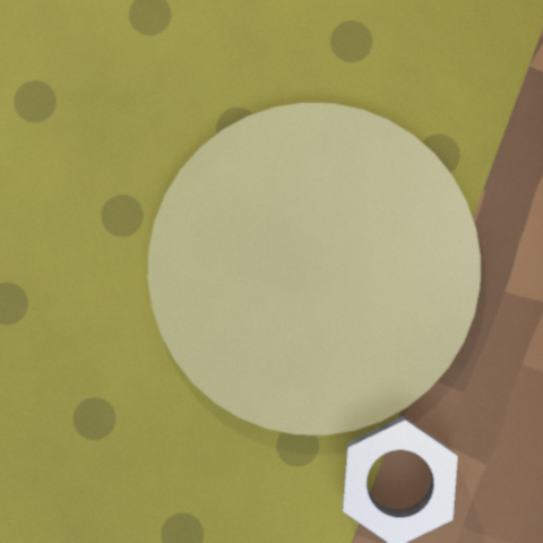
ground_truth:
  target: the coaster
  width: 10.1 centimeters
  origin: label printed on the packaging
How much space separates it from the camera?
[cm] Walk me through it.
Real size ≈ 10.1 cm (from the question)
Edge pixels: (157, 321), (471, 216)
Size in pixels = √((471 − 157)² + (321 − 216)²) = 331 px
Focal length ≈ 1300 px
Depth = focal length × real size / size in pixels = 1300 × 10.1 / 331 = 39.7 cm
